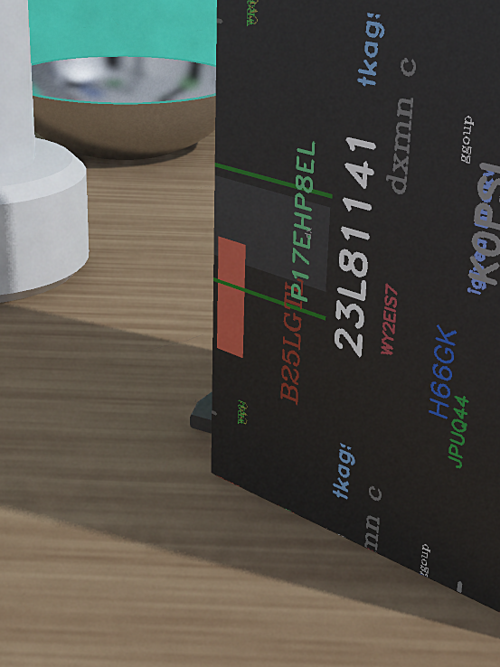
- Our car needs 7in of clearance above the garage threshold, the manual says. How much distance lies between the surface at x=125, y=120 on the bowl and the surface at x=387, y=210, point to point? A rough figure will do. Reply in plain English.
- Straight line: 11in.
